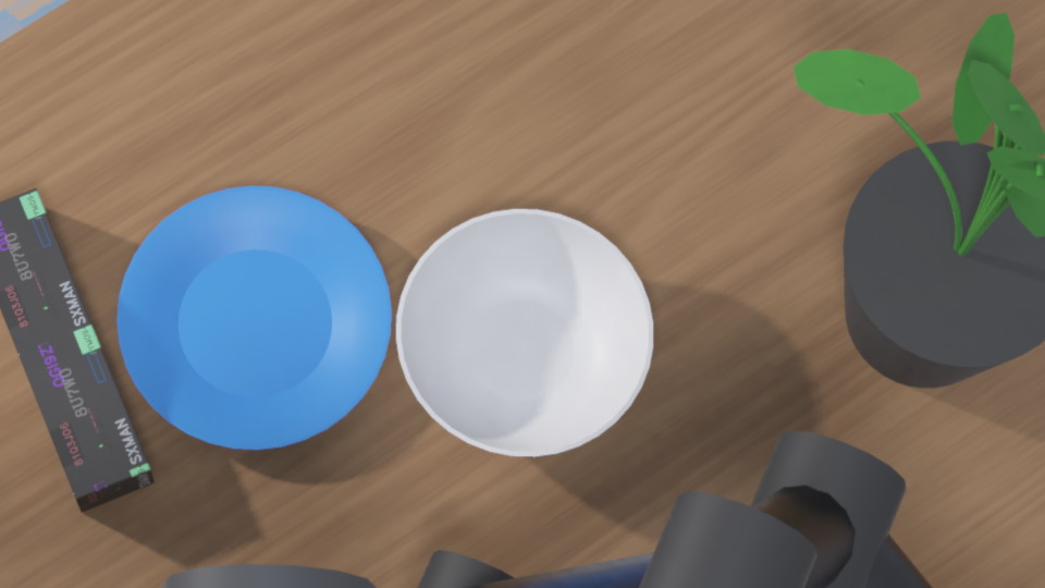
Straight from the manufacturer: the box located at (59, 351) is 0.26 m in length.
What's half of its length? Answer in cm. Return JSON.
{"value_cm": 13}

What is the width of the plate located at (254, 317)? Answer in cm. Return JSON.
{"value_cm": 22}

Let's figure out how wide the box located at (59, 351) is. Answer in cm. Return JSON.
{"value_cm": 6}

